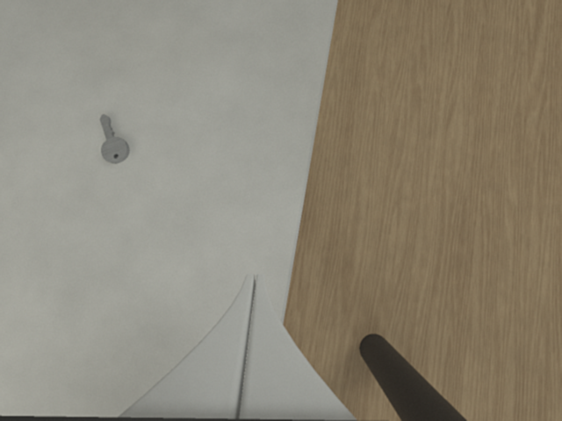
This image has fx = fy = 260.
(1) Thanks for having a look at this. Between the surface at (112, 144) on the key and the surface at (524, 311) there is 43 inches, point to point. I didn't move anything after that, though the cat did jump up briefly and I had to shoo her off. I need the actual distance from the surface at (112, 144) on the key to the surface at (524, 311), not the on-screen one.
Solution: 43 inches
